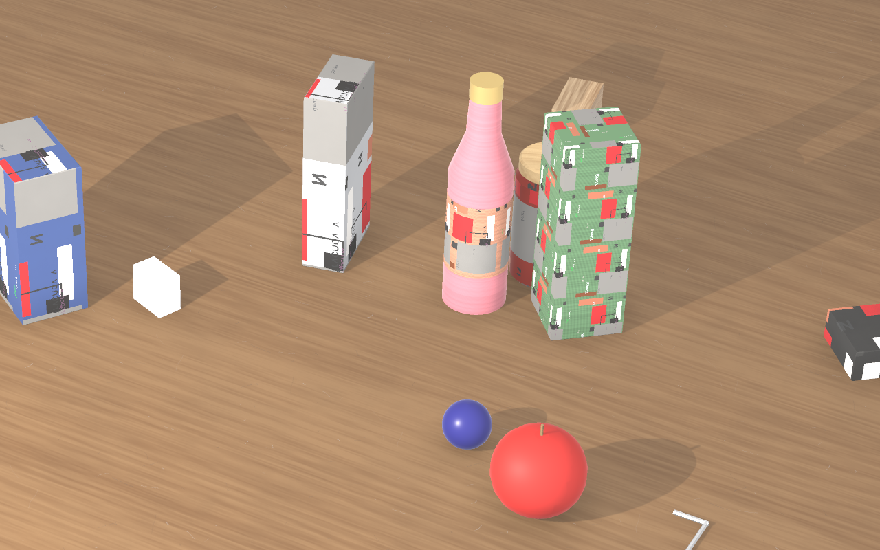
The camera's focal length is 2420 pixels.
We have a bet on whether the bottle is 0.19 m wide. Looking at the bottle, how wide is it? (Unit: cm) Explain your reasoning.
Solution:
Distance from the camera: about 218.0 cm
Edges: (447, 191), (512, 195)
Size in the image = sqrt((512 - 447)^2 + (195 - 191)^2) = 65 px
Actual size = distance from the camera * size in the image / focal length = 218.0 * 65 / 2420 = 5.9 cm
